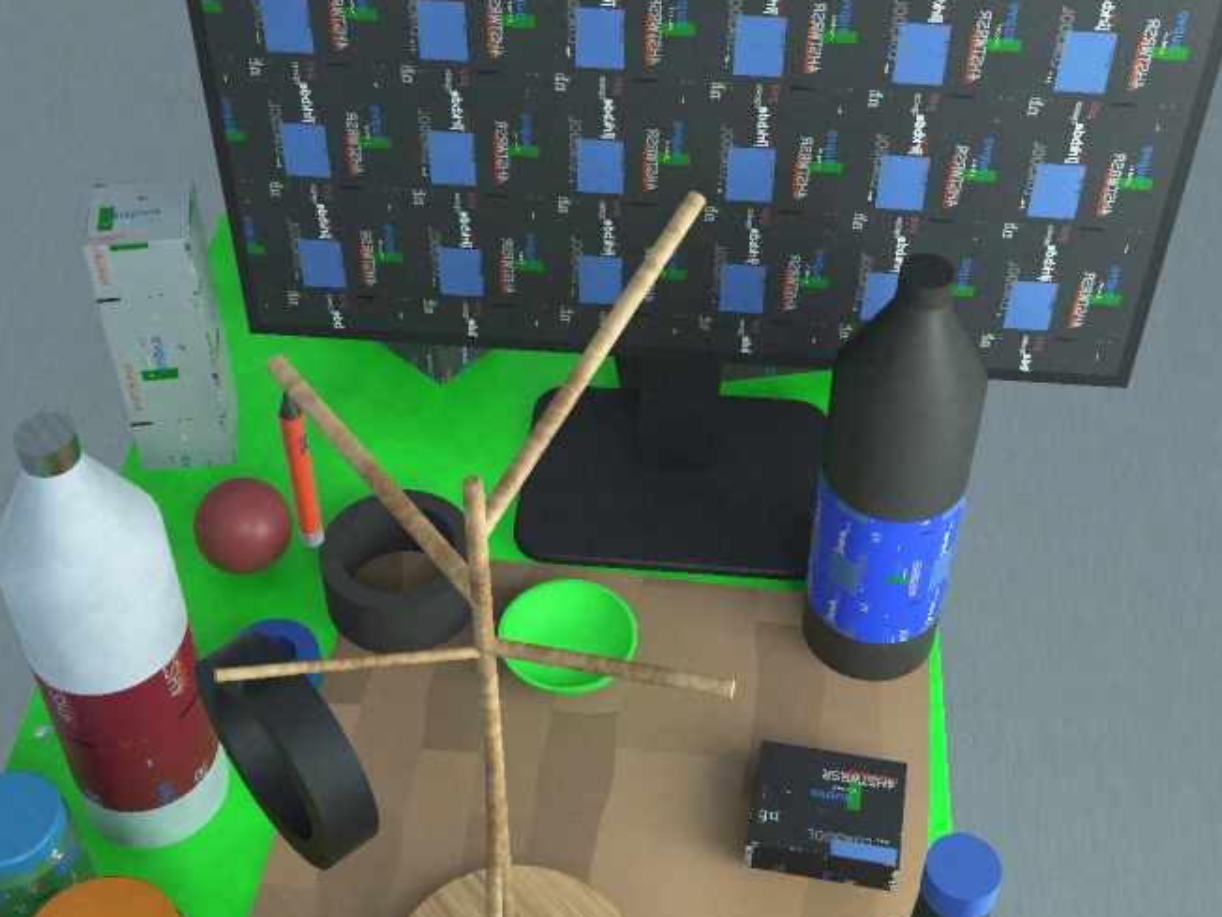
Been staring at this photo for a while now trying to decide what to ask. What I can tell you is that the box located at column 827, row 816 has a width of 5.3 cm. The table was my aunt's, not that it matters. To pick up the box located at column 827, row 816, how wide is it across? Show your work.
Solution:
Actual span ≈ 5.3 cm (given)
No estimate is needed, so the answer is 5.3 cm.
